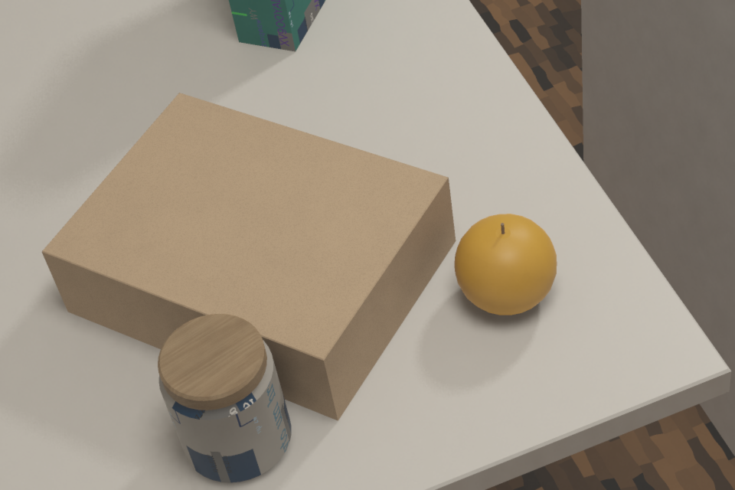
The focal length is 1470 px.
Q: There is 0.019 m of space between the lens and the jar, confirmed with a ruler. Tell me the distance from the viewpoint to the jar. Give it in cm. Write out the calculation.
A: 0.019 m can't be right, so I'll go by the picture.
Actual size ~ 8.0 cm
Opposite edges: (170, 416), (278, 380)
Size in the image = sqrt((278 - 170)**2 + (416 - 380)**2) = 114 px
Depth = focal length * actual size / size in the image = 1470 * 8.0 / 114 = 103.2 cm
